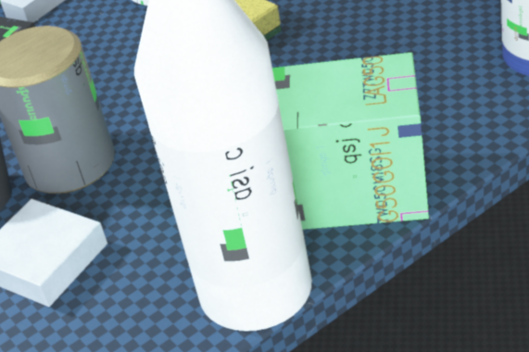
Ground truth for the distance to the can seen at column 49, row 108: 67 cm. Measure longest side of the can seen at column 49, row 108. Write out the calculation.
Distance from the camera ≈ 67.0 cm (your figure)
Endpoints: (22, 31), (75, 190)
Size in pixels = √((75 - 22)² + (190 - 31)²) = 168 px
Focal length ≈ 1080 px
Actual size = distance from the camera · size in pixels / focal length = 67.0 · 168 / 1080 = 10.4 cm
